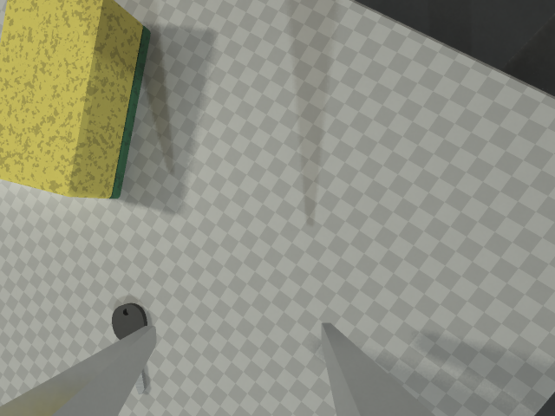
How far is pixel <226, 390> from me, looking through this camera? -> 0.18 metres
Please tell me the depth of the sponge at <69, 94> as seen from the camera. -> 0.16 metres
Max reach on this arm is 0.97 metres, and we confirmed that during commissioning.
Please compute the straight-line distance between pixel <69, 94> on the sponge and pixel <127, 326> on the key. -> 0.13 metres
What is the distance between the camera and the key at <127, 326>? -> 0.19 metres
